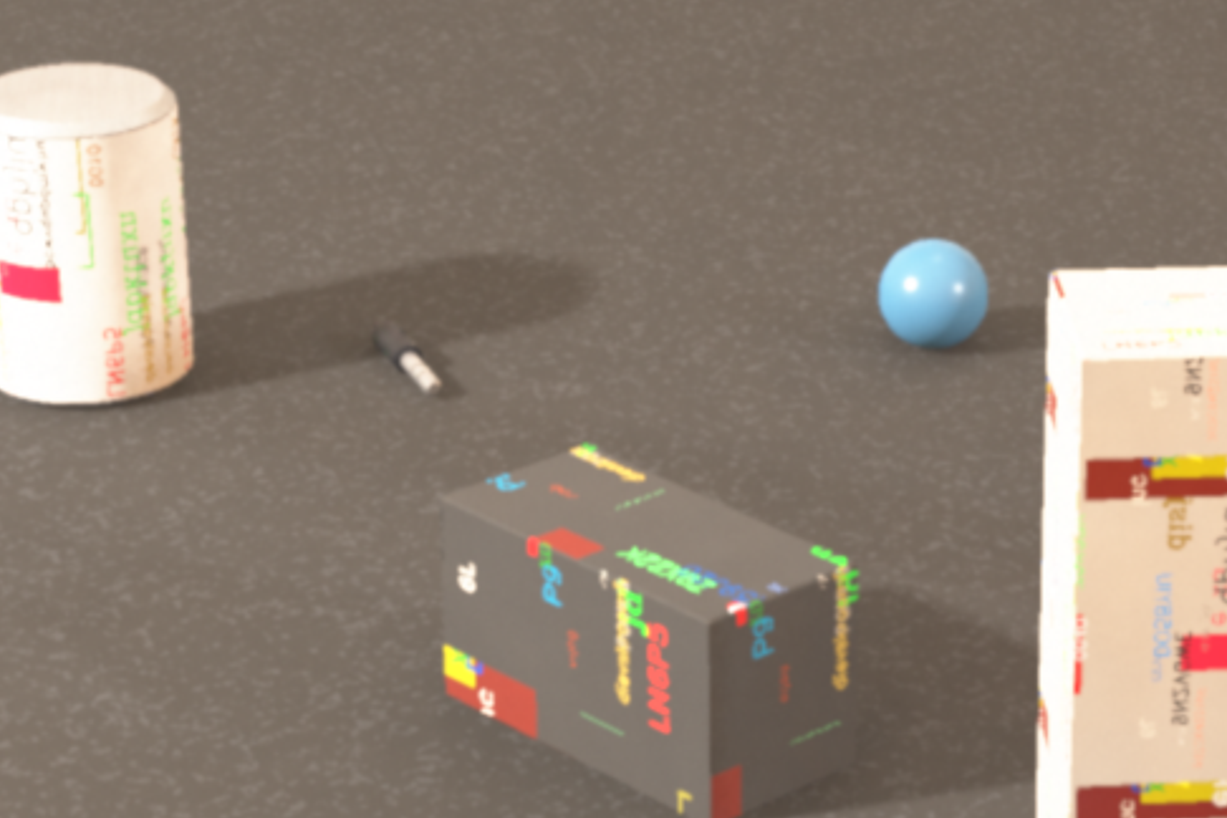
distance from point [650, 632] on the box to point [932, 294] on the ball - 36 cm
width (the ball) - 4 cm
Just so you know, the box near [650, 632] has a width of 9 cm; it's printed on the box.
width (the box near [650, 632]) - 9 cm
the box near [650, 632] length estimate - 14 cm
